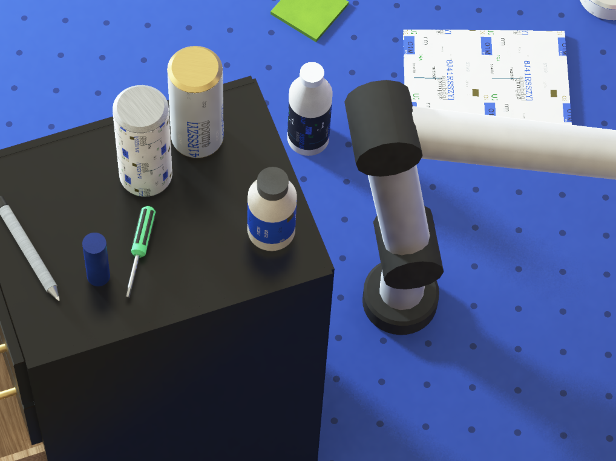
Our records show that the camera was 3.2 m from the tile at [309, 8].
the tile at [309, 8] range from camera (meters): 3.2
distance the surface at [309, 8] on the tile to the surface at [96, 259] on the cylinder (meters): 1.06
